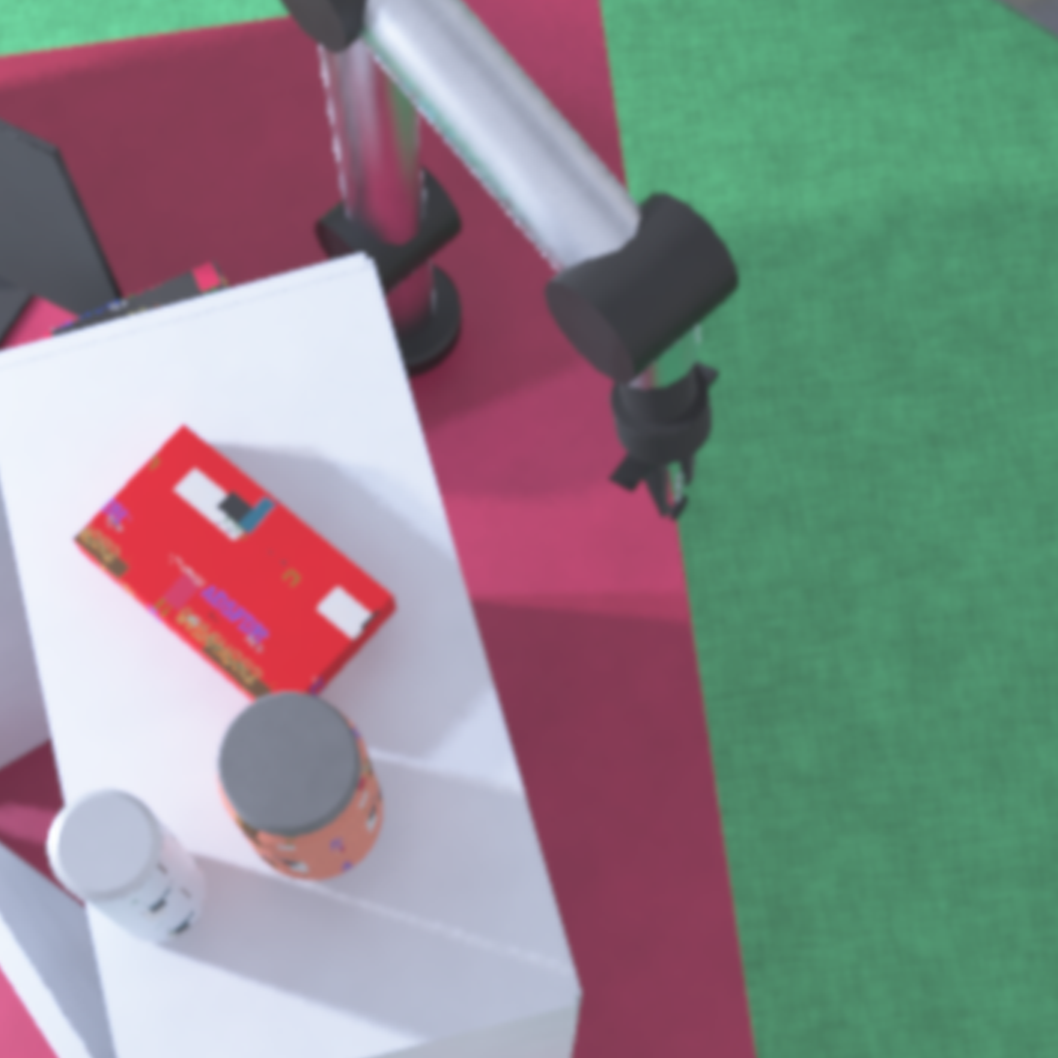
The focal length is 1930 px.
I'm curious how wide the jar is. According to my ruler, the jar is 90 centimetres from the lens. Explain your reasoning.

Distance from the camera: about 90.0 cm (given)
Endpoints: (234, 819), (365, 753)
Apparent span = sqrt((365 - 234)^2 + (819 - 753)^2) = 147 px
True span = distance from the camera * apparent span / focal length = 90.0 * 147 / 1930 = 6.9 cm
